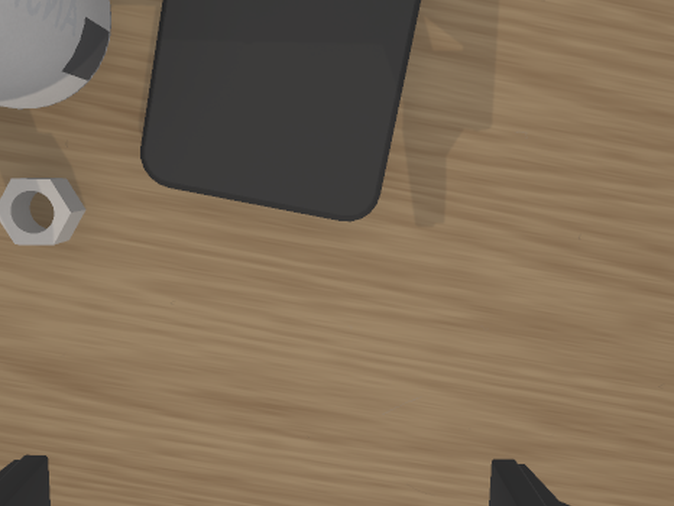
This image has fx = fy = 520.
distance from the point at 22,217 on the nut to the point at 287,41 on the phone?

9.5 cm

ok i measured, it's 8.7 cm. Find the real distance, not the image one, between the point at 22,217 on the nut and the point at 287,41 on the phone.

8.7 cm

